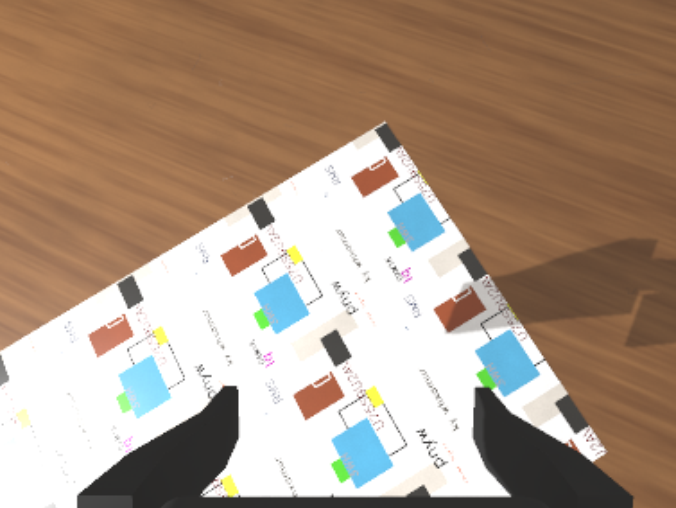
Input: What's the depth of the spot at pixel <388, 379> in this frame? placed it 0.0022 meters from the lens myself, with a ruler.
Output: 0.0022 meters can't be right. It looks like about 0.23 meters.
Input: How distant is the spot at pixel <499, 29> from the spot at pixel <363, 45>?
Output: Roughly 0.08 meters
